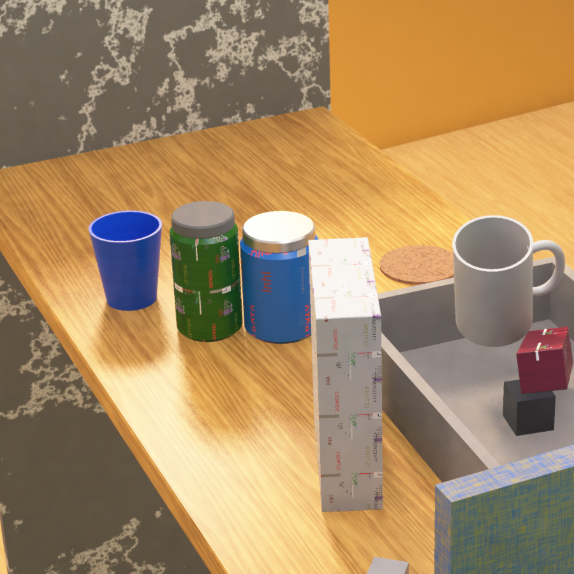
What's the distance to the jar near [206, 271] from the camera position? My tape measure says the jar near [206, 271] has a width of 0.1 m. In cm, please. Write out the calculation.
Real size = 10.0 cm (given)
Opposite edges: (172, 273), (239, 269)
Size in the image = √((239 - 172)² + (273 - 269)²) = 67 px
Focal length ≈ 1640 px
Depth = focal length × real size / size in the image = 1640 × 10.0 / 67 = 244.8 cm
